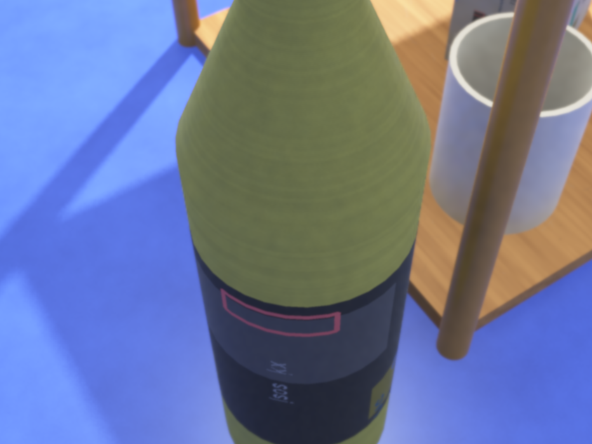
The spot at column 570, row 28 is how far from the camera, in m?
0.412
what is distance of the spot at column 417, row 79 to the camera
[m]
0.518
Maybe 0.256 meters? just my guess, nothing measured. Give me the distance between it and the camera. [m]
0.518
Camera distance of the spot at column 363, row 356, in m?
0.298
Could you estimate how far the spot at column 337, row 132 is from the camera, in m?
0.219
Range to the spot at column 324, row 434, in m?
0.338
